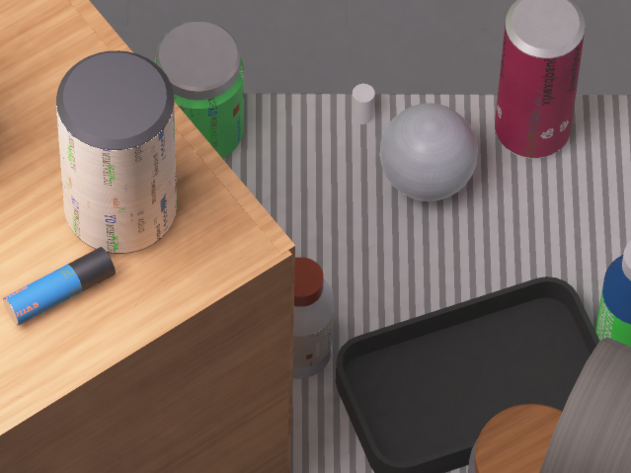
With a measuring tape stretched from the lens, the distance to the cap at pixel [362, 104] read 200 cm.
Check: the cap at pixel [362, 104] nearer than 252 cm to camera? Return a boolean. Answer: True
